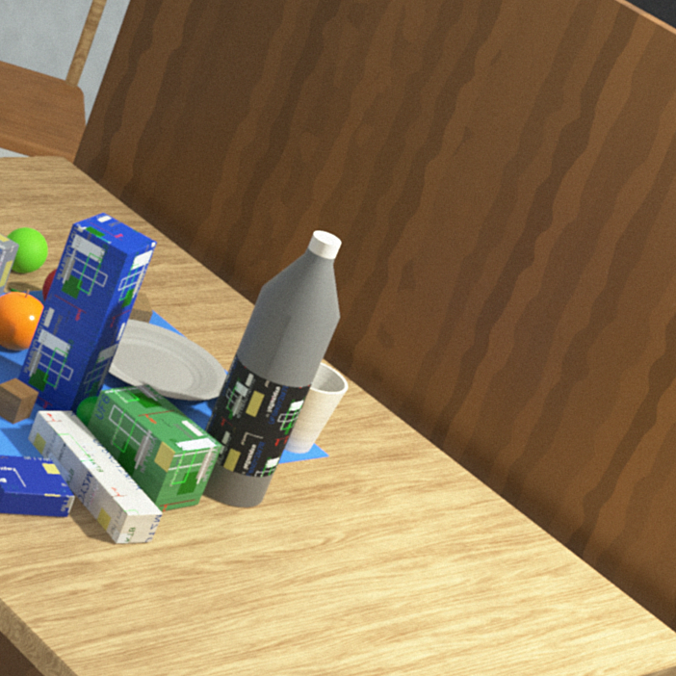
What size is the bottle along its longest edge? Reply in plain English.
Around 1 ft, longest side.

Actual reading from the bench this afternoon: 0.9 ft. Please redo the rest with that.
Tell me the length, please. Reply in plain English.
From what you told me, 0.9 ft.

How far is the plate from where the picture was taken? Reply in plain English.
It's 7.6 ft away.

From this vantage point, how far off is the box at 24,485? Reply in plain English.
6.4 ft from the camera.

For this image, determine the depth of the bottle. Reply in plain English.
6.6 ft.

